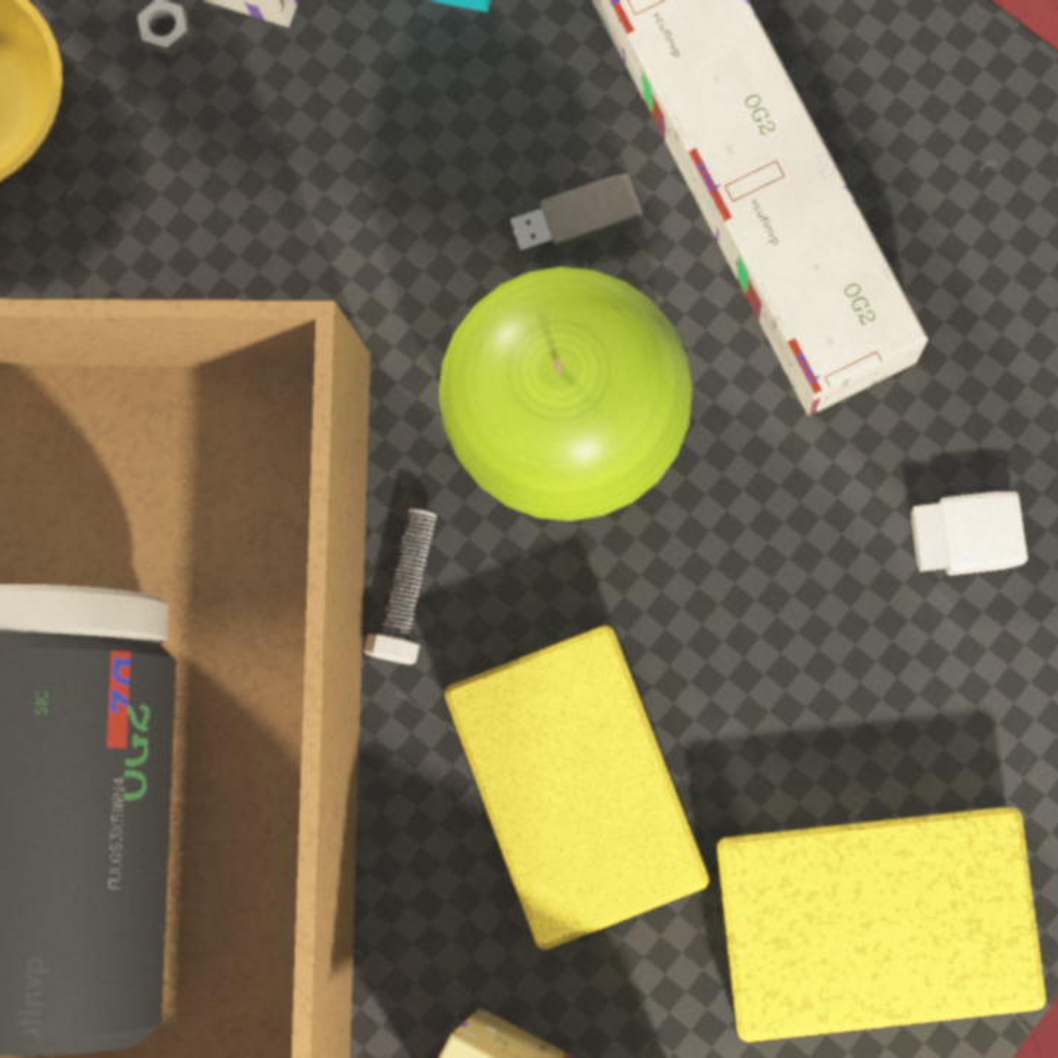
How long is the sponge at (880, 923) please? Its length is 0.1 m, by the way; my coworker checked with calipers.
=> 0.1 m
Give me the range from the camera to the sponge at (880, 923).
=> ~0.674 m
